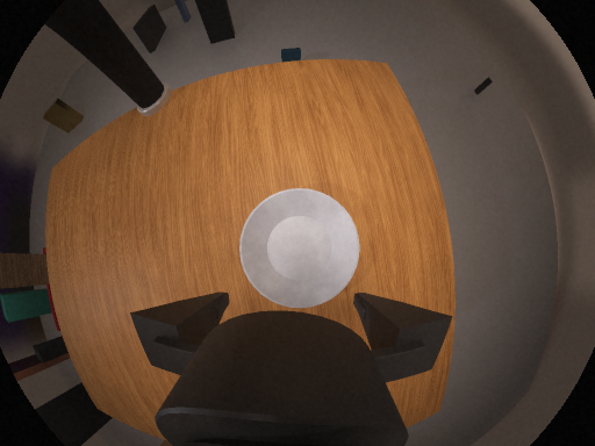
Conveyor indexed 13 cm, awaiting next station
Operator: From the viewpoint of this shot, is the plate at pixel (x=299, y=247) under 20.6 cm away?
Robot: Nope
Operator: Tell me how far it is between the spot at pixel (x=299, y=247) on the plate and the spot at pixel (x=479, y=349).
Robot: 234.8 cm
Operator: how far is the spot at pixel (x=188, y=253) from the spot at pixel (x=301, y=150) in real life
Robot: 24.8 cm
